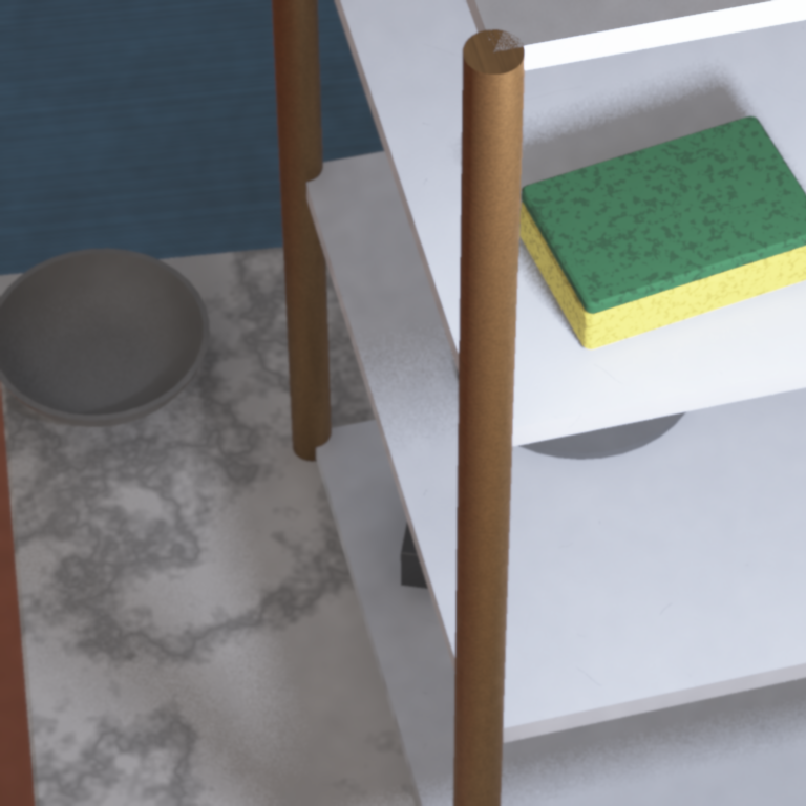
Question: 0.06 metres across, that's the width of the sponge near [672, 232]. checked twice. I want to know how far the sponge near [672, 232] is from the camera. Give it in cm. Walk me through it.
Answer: Real span = 6.0 cm (from the question)
Opposite edges: (646, 148), (700, 313)
Span in pixels = √((700 - 646)² + (313 - 148)²) = 174 px
Focal length ≈ 3590 px
Distance from the camera = focal length · real span / span in pixels = 3590 · 6.0 / 174 = 123.8 cm
